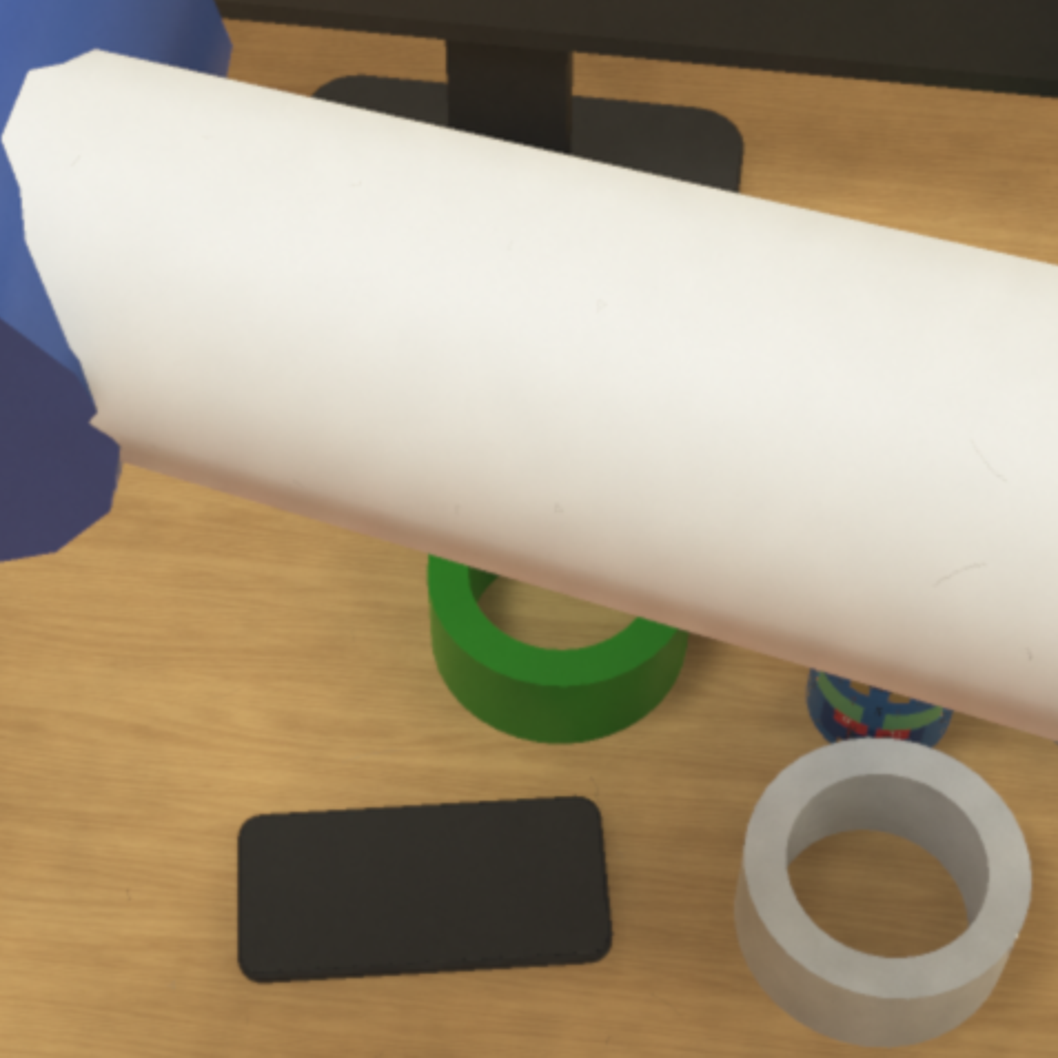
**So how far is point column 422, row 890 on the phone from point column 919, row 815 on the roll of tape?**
About 7.8 inches

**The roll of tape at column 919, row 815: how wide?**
About 4.1 inches

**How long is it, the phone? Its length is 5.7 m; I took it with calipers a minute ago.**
I think there's been a mix-up: it looks like 5.7 inches, not 5.7 m.

